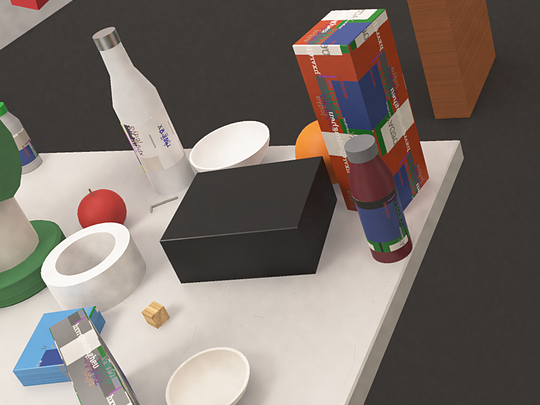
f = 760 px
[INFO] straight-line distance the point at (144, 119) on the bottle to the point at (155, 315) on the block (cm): 28
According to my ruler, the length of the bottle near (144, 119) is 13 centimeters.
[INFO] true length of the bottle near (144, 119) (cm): 13
